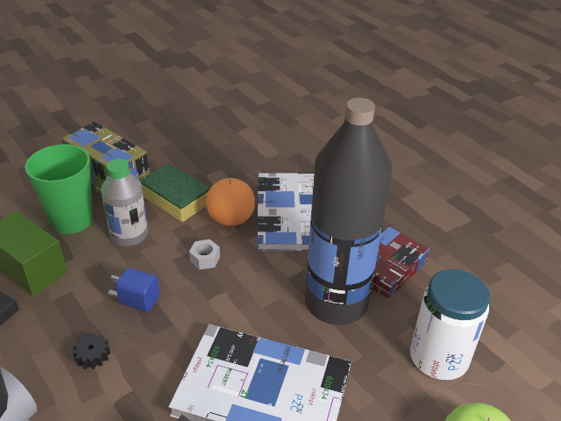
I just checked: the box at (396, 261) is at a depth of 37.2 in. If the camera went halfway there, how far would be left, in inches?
18.6

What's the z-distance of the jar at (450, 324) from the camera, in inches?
29.8

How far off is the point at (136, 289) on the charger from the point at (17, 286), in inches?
7.6

